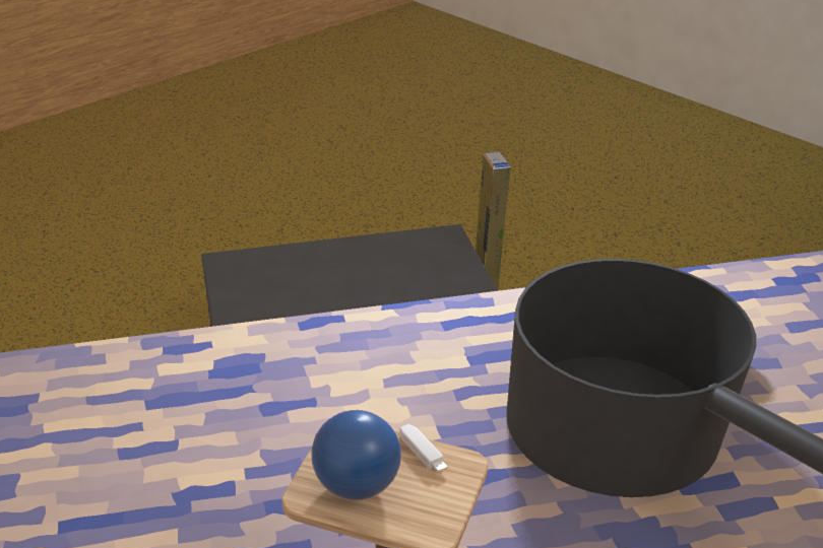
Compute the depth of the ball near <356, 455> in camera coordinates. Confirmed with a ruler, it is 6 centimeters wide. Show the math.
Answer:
True size ≈ 6.0 cm, as given
Edge pixels: (311, 455), (400, 455)
Size in pixels = 400 - 311 = 89 px
Focal length ≈ 980 px
Distance = focal length * true size / size in pixels = 980 * 6.0 / 89 = 66.1 cm
